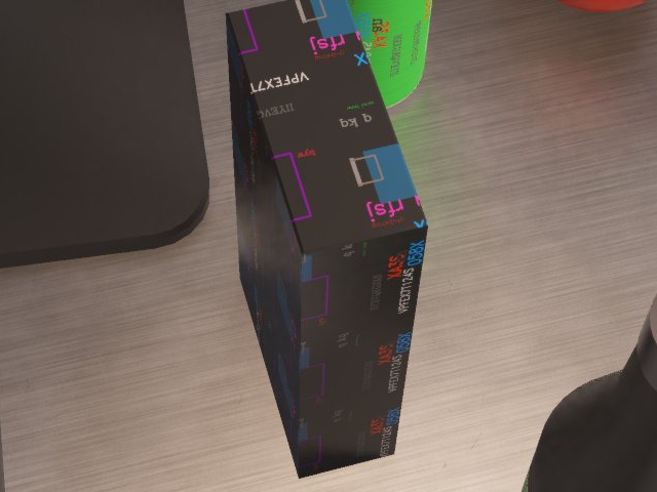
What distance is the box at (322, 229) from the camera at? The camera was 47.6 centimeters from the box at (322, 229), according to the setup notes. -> 47.6 centimeters.
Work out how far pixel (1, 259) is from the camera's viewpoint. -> 65.9 centimeters.
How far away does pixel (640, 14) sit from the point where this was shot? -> 73.4 centimeters.
